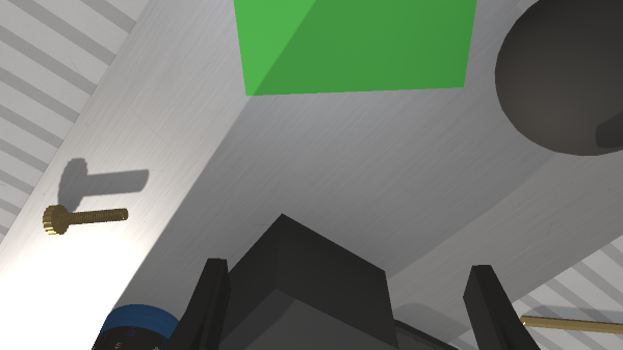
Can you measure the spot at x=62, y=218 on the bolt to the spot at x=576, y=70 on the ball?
8.4 in.
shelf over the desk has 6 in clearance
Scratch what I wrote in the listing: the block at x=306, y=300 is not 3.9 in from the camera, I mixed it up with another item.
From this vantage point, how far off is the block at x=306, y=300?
7.4 in.
